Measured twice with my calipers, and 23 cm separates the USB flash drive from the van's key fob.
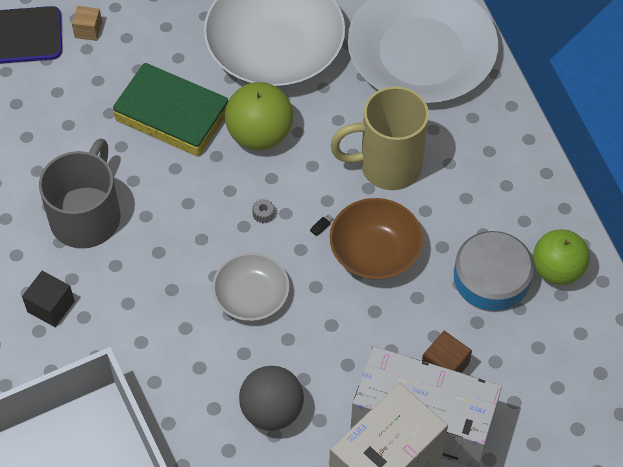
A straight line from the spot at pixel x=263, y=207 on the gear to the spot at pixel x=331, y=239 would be 10 cm long.
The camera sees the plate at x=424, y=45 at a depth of 180 cm.
